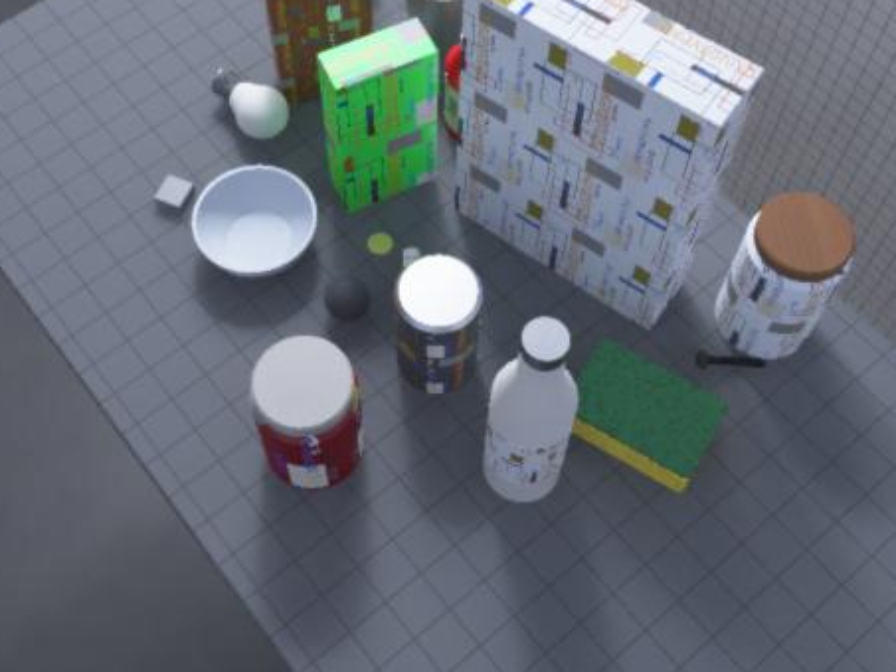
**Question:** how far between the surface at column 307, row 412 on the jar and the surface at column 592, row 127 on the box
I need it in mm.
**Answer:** The 3D distance between the surface at column 307, row 412 on the jar and the surface at column 592, row 127 on the box comes to 283 millimetres.

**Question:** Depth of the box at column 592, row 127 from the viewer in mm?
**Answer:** The box at column 592, row 127 is at a depth of 874 millimetres.

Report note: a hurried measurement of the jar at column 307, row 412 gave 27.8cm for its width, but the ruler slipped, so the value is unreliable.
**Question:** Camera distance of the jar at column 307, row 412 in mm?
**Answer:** The camera is separated from the jar at column 307, row 412 by 874 millimetres.

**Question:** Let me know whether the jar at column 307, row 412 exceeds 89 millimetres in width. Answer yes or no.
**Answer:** no

